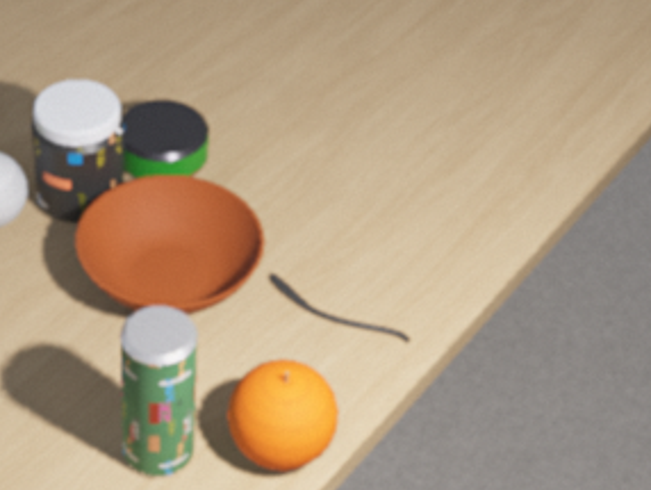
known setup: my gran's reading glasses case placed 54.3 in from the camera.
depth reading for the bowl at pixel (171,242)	48.4 in
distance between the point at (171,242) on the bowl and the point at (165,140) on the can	4.1 in
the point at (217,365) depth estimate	45 in
